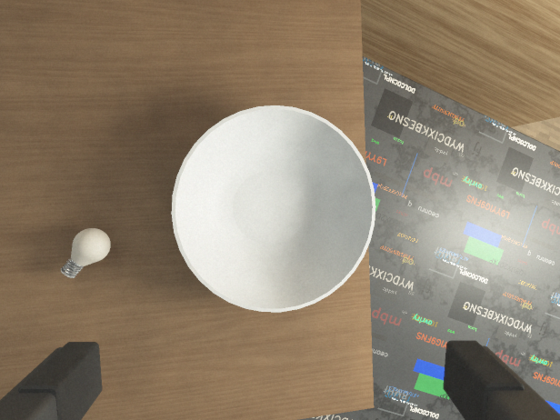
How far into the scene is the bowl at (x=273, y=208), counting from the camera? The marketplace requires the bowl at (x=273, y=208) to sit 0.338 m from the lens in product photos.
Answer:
0.374 m
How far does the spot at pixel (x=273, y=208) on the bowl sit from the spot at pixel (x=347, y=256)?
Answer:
0.085 m
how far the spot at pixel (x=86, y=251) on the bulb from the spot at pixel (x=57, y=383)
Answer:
0.258 m
